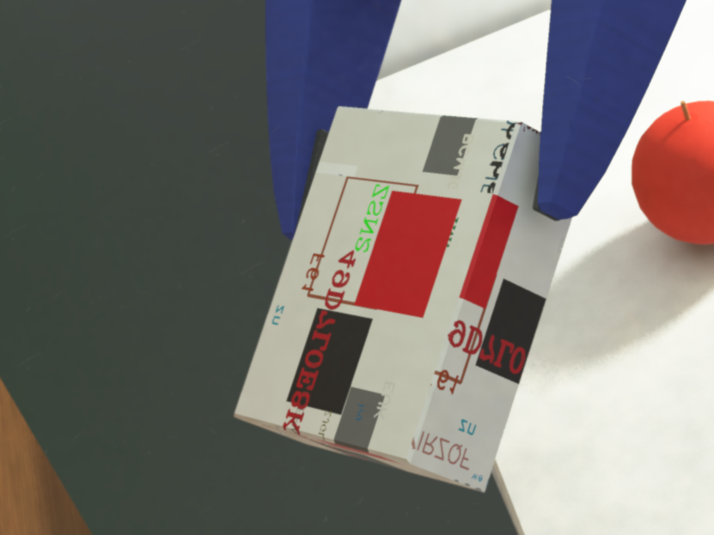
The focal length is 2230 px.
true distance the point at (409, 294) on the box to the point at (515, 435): 507 mm
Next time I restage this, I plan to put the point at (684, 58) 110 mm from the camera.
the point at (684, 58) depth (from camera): 1189 mm
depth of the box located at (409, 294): 505 mm
